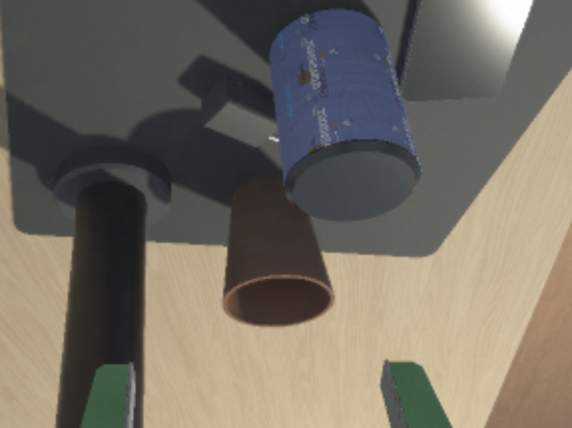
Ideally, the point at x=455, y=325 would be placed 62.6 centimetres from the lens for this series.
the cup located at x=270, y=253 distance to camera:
55.4 centimetres
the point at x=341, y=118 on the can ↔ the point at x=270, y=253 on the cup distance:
16.8 centimetres
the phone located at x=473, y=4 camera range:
46.2 centimetres
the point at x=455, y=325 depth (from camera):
85.6 centimetres
